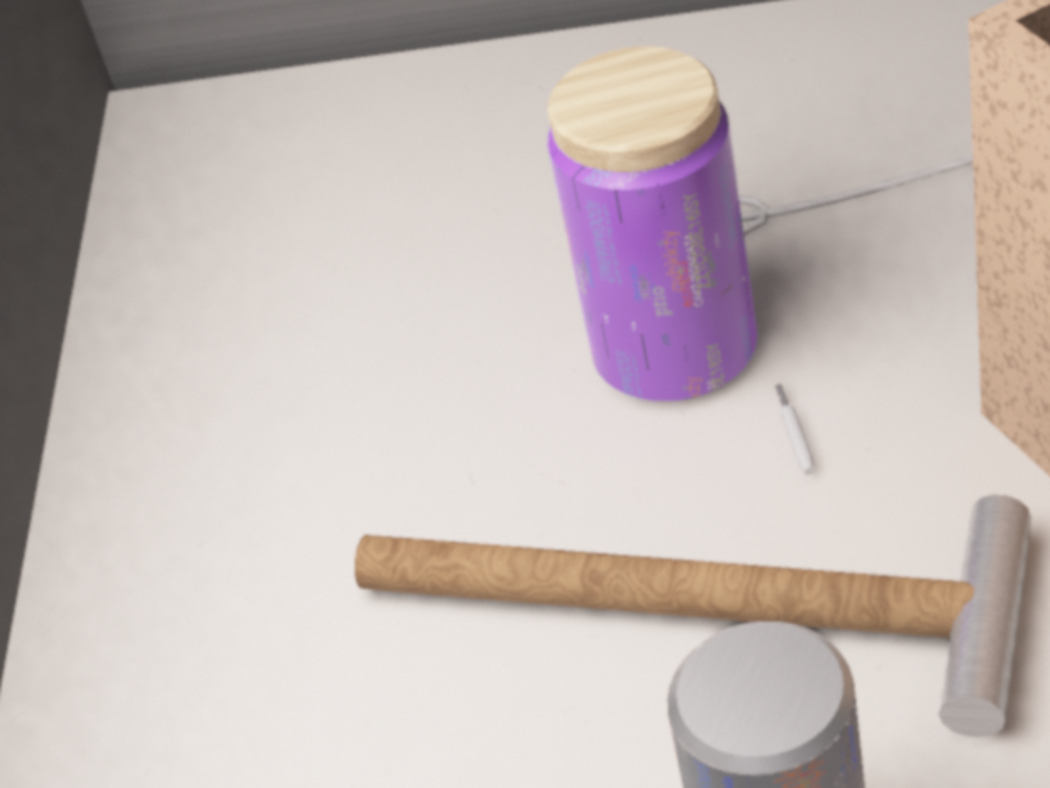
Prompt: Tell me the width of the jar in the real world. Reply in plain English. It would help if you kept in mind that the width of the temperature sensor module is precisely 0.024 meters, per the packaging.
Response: My estimate is 0.078 meters.

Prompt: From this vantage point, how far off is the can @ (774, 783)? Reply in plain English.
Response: 0.736 meters, roughly.

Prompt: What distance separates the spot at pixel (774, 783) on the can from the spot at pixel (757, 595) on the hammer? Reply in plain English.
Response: My estimate is 0.183 meters.

